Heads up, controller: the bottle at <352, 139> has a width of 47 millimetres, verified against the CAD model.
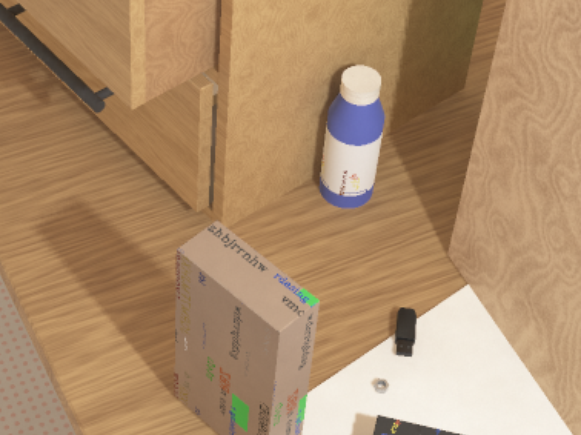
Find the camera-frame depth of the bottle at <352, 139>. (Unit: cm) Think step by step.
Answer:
Real size ≈ 4.7 cm (from the question)
Edge pixels: (327, 133), (380, 140)
Size in pixels = √((380 - 327)² + (140 - 133)²) = 53 px
Focal length ≈ 1500 px
Depth = focal length × real size / size in pixels = 1500 × 4.7 / 53 = 133.0 cm
